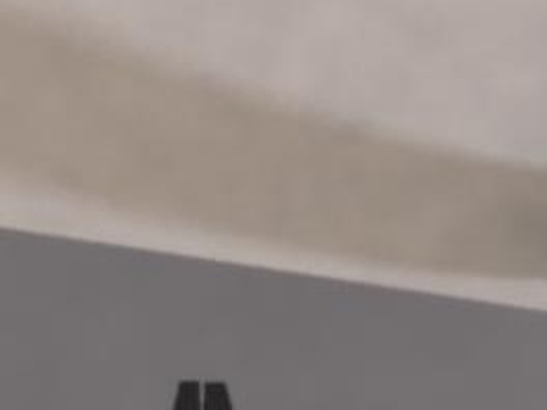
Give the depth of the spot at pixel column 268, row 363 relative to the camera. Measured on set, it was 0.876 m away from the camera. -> 0.876 m
